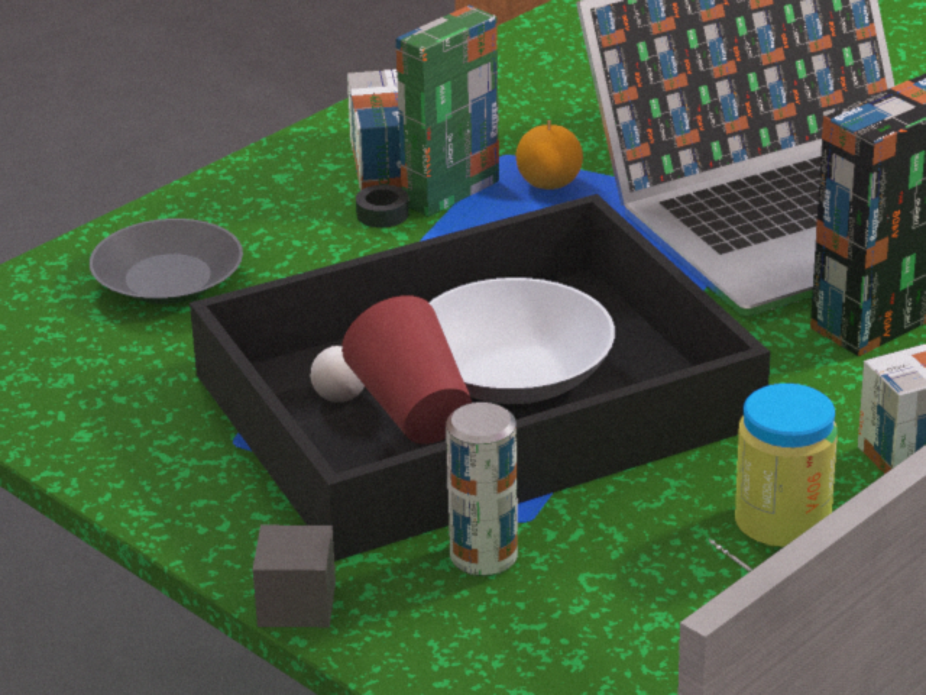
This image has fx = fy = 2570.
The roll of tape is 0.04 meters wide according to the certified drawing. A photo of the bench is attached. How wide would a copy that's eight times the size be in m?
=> 0.32 meters
